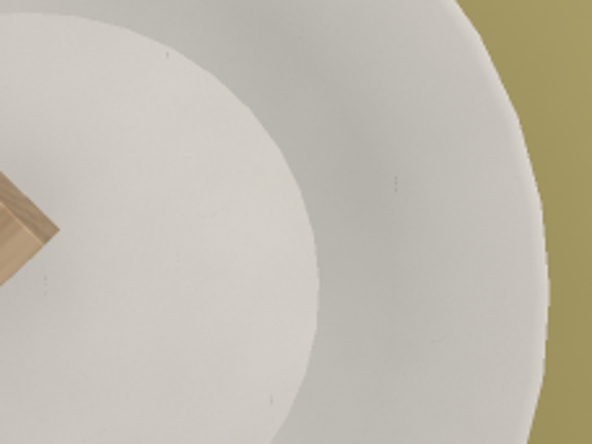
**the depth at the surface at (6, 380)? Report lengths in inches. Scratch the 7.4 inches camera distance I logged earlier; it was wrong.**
8

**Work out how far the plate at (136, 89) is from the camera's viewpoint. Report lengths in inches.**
7.8

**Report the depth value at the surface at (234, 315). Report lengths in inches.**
8.1

